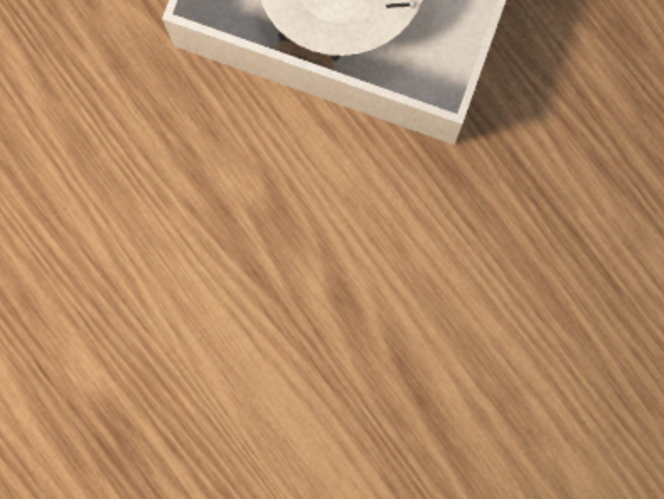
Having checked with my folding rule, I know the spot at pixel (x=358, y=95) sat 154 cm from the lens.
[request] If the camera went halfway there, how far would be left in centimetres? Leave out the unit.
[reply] 77
